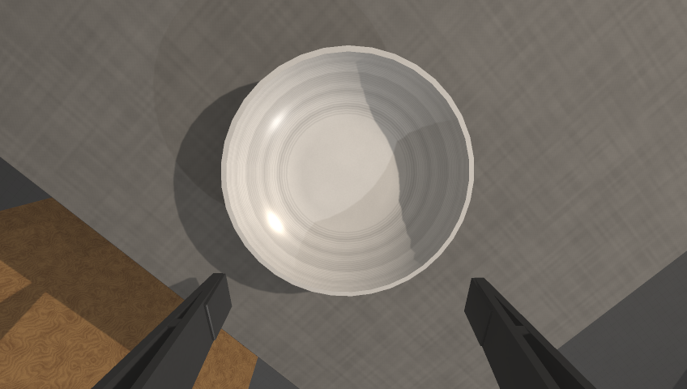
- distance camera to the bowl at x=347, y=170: 7.9 inches
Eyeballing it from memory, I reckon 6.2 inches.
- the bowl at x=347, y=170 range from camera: 7.9 inches
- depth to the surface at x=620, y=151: 8.3 inches
